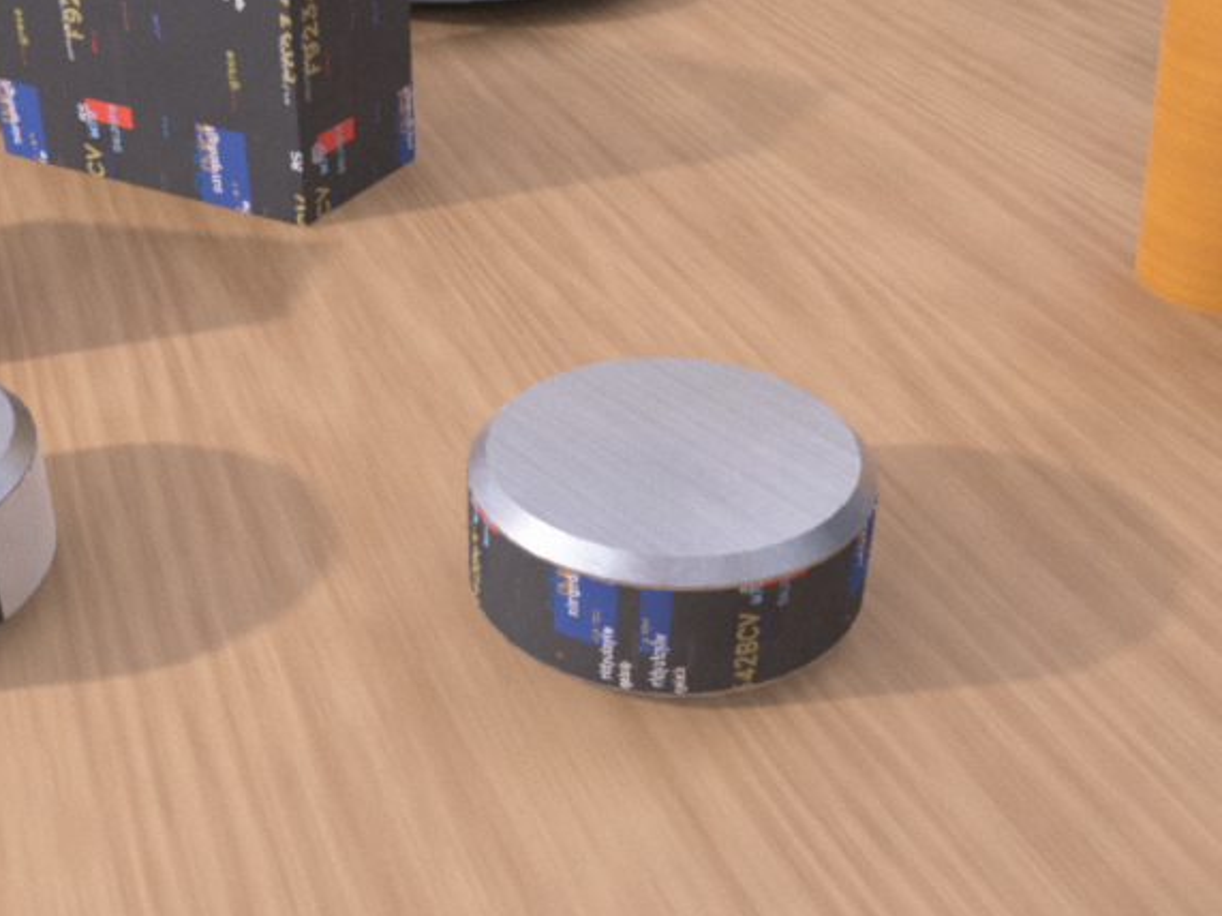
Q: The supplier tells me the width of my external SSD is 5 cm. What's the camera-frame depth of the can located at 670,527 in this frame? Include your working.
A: Physical size ~ 8.0 cm
Edge pixels: (469, 528), (872, 528)
Apparent size = 872 - 469 = 403 px
Focal length ~ 1650 px
Distance = focal length * physical size / apparent size = 1650 * 8.0 / 403 = 32.8 cm
